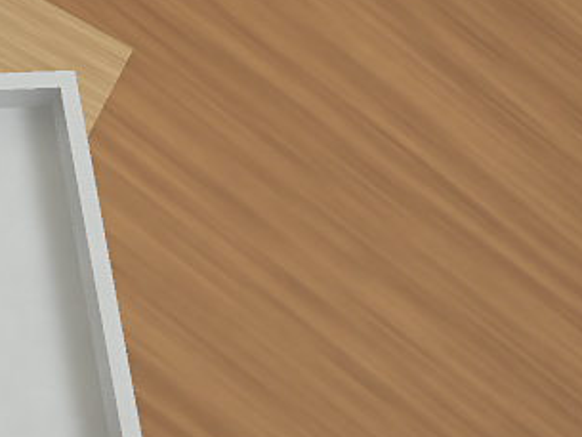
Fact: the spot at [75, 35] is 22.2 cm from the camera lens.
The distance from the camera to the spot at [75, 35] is 22.2 cm.
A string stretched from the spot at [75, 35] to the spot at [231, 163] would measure 3.9 cm.
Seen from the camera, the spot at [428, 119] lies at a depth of 24.9 cm.
